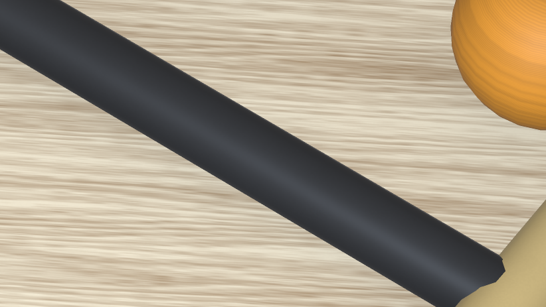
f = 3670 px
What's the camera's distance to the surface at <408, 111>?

~49.1 inches.

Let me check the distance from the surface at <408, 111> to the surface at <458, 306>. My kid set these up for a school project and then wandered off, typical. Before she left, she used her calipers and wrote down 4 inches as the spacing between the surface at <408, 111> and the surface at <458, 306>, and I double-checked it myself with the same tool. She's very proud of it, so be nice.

4 inches.

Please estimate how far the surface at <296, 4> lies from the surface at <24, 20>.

~4.1 inches.

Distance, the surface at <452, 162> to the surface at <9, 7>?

~6.4 inches.

